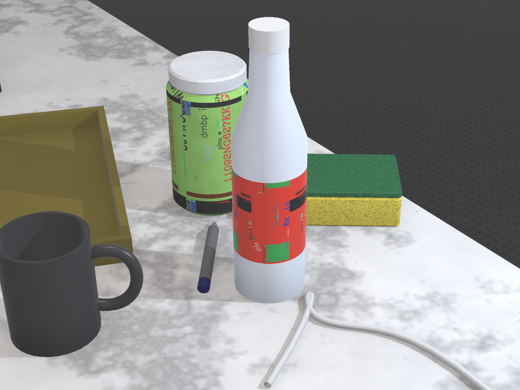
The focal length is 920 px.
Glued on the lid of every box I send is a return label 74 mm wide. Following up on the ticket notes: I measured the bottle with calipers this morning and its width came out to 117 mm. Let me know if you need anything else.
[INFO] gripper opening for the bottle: 117 mm
